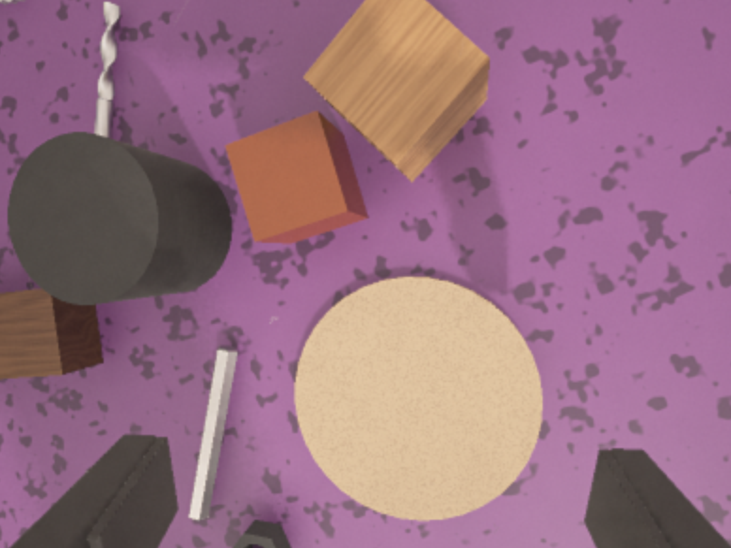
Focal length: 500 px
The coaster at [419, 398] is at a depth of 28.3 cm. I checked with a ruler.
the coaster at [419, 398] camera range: 28.3 cm
